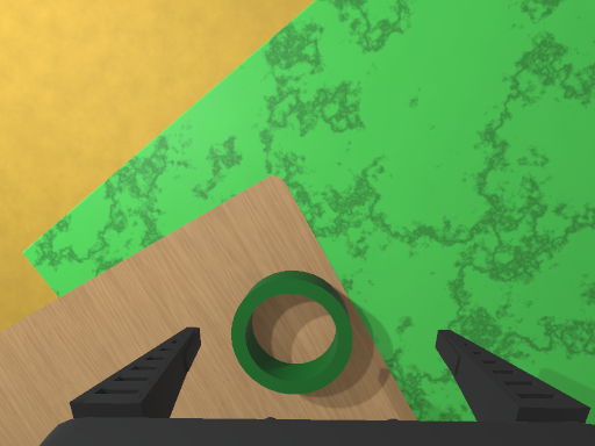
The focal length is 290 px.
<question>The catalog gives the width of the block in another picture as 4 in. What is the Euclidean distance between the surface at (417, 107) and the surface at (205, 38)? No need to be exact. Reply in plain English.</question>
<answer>Roughly 33 in in a straight line.</answer>
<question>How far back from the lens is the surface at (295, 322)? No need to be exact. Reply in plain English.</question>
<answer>Approximately 10 in.</answer>
